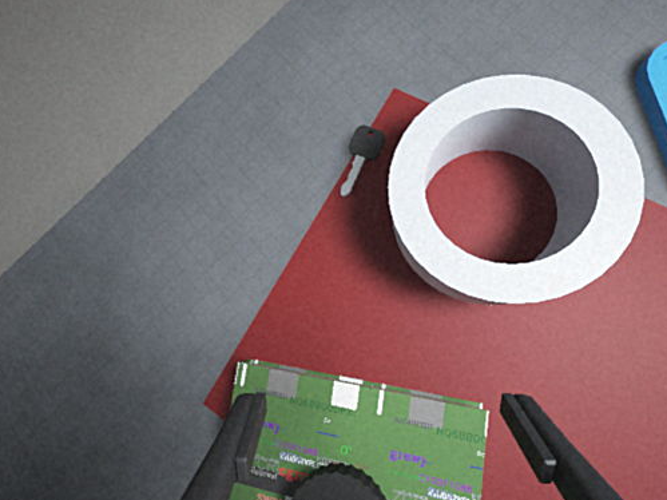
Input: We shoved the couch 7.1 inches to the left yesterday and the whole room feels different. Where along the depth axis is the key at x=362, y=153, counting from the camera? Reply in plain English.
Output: The depth is 9.3 inches.
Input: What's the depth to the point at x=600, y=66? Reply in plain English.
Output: That's 8.8 inches.
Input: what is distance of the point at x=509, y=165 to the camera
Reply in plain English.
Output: Roughly 8.7 inches.
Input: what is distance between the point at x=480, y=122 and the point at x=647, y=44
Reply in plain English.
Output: 4.9 inches
